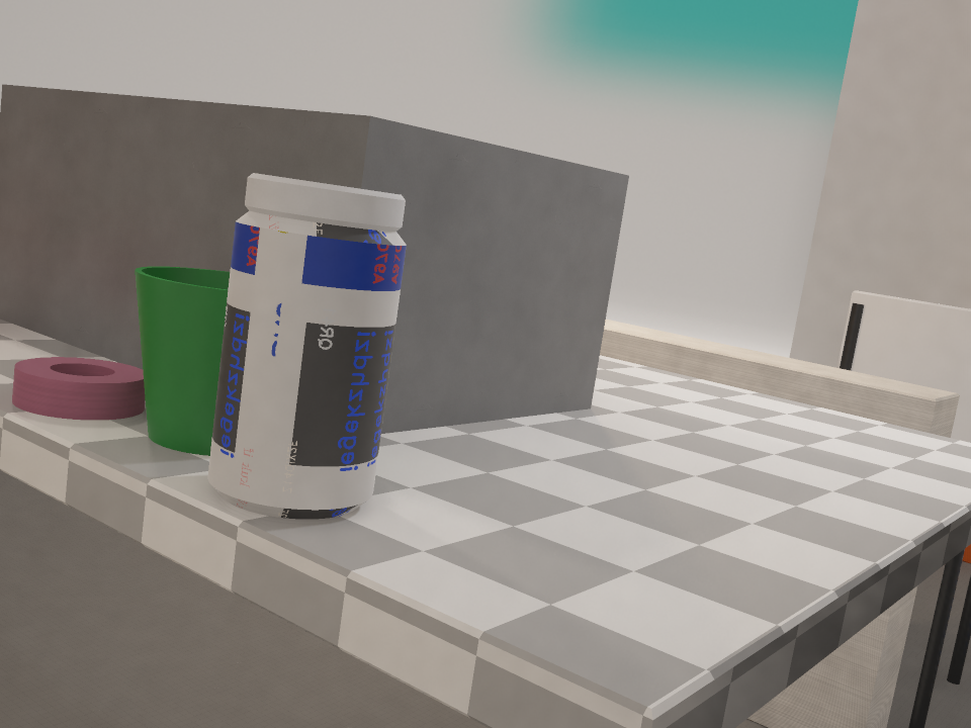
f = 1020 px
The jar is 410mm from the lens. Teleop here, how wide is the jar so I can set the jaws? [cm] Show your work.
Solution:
Depth ≈ 41.0 cm (from the question)
Edge pixels: (222, 339), (390, 361)
Apparent size = √((390 − 222)² + (361 − 339)²) = 169 px
True size = depth × apparent size ÷ focal length = 41.0 × 169 ÷ 1020 = 6.8 cm
